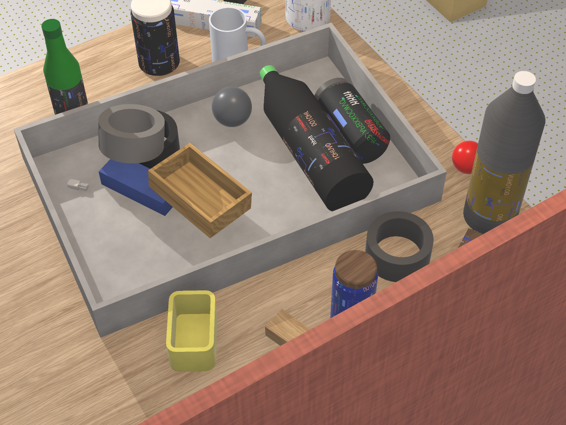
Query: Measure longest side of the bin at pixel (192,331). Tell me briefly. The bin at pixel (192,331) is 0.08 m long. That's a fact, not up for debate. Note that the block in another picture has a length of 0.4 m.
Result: According to the information above, 0.08 m.
